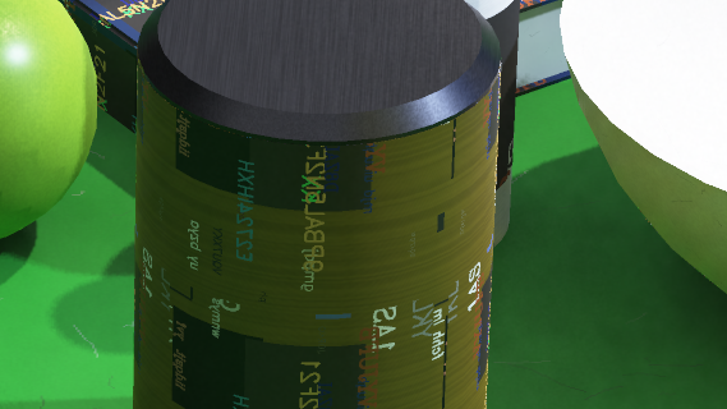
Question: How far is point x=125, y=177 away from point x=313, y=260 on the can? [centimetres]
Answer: about 19 cm

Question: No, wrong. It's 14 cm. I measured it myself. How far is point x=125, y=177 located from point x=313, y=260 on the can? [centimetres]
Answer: 14 cm

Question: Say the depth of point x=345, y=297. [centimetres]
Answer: about 97 cm

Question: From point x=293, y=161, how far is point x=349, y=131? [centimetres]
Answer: about 1 cm

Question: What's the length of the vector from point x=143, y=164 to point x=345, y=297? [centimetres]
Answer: about 4 cm

